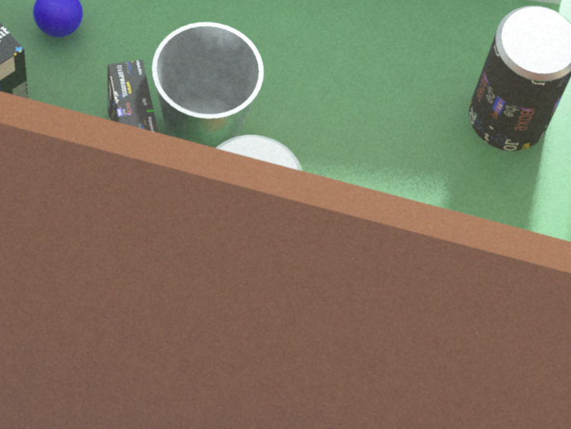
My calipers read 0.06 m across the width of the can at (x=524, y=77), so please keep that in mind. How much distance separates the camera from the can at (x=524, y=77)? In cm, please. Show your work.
Real size ≈ 6.0 cm, as given
Edges: (484, 64), (563, 93)
Apparent size = √((563 − 484)² + (93 − 64)²) = 84 px
Focal length ≈ 1760 px
Distance = focal length × real size ÷ apparent size = 1760 × 6.0 ÷ 84 = 125.7 cm
